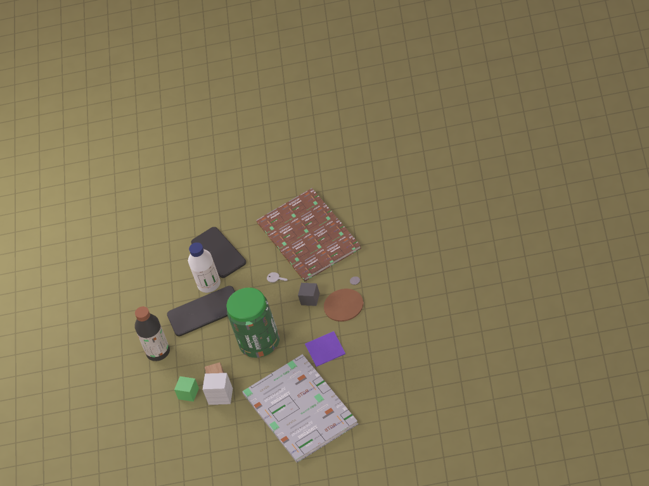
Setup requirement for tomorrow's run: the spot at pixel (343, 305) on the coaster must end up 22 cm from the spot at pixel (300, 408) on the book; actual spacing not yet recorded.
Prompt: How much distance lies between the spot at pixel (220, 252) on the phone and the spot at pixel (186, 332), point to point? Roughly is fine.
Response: ~22 cm.

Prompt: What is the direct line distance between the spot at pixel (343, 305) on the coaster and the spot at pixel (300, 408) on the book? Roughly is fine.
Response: ~28 cm.

